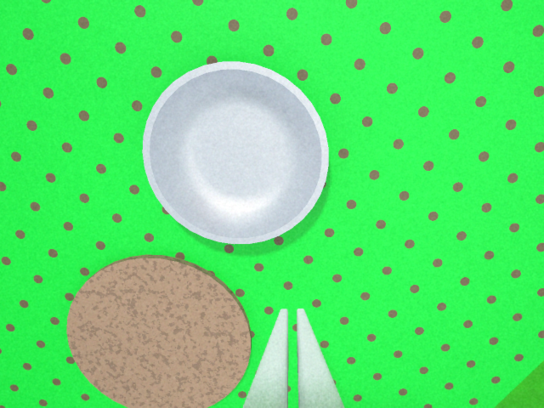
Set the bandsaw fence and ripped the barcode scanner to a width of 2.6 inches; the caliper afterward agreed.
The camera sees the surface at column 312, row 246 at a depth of 9.1 inches.
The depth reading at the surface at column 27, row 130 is 8.8 inches.
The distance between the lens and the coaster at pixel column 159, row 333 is 9.8 inches.
